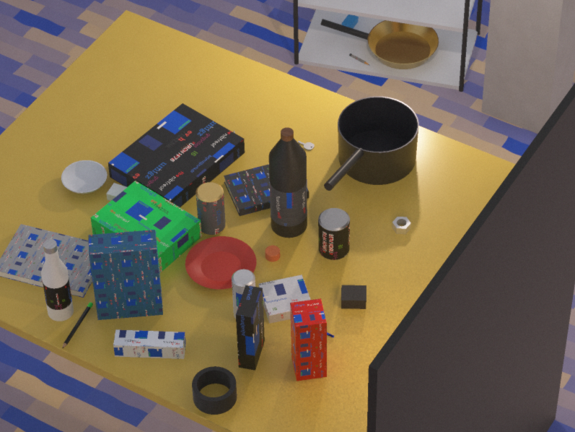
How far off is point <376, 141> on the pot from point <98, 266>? ~2.9 ft.
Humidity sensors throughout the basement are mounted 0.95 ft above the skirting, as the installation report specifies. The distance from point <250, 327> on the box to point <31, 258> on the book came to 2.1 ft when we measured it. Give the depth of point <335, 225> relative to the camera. ~14.3 ft.
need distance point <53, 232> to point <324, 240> ~2.2 ft.
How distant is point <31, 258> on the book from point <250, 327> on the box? 2.1 ft.
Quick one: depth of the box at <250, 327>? ~13.5 ft.
